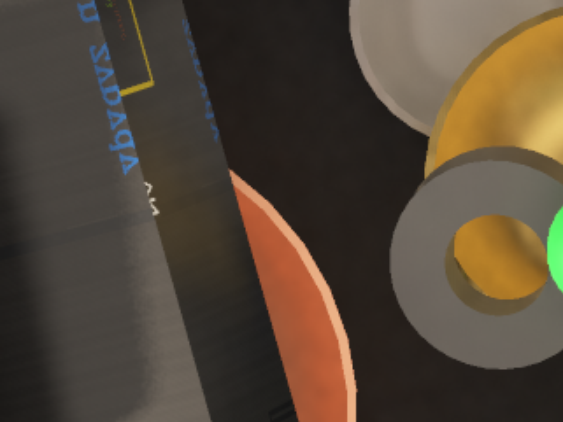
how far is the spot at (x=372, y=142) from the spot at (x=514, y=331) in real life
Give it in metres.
Around 0.13 meters, point to point.

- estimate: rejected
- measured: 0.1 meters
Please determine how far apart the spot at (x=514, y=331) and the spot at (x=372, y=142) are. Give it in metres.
I get 0.1 meters.

